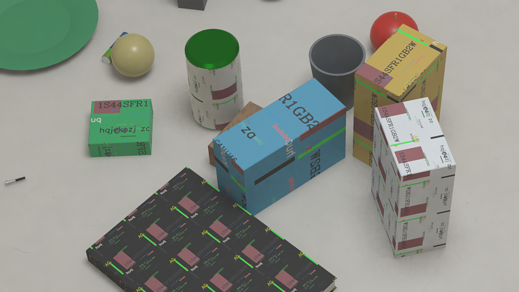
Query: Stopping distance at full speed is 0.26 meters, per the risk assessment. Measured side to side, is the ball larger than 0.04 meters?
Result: Yes.
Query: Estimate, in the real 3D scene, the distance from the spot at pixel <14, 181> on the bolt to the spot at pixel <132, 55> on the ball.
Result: About 0.22 meters.
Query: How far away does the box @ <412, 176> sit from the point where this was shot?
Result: About 1.34 meters.
